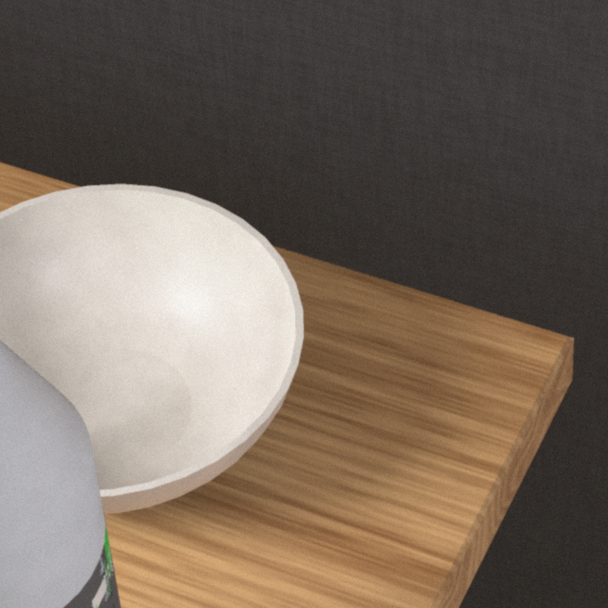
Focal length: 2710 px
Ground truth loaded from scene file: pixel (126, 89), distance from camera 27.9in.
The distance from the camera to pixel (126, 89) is 27.9in.
